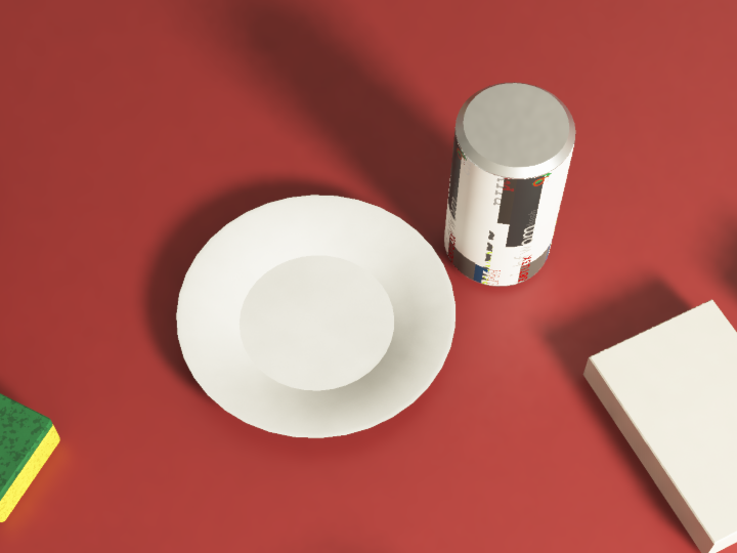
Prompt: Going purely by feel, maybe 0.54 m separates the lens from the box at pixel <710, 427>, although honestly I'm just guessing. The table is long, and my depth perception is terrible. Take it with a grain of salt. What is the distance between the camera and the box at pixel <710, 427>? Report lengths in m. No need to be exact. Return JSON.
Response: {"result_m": 0.73}

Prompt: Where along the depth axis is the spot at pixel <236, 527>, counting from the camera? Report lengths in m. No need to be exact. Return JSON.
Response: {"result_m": 0.73}

